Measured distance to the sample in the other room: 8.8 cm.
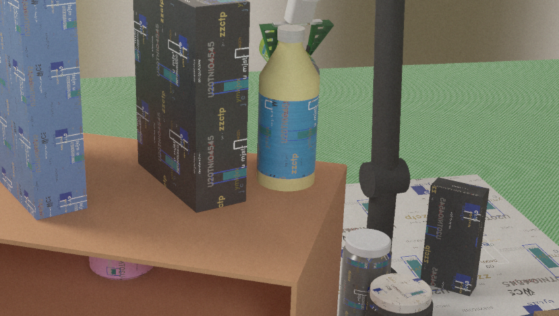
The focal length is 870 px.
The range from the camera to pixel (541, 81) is 559.1 cm.
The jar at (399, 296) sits 112.9 cm from the camera.
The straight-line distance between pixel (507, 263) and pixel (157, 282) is 64.1 cm.
